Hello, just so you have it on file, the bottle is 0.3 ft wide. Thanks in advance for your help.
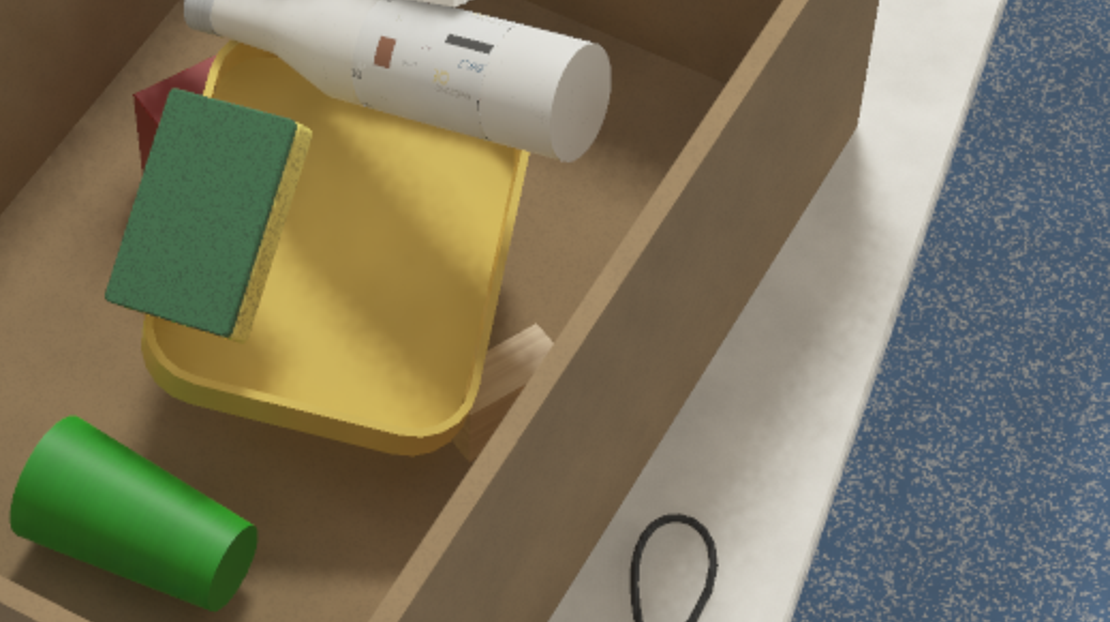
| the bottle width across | 0.3 ft. |
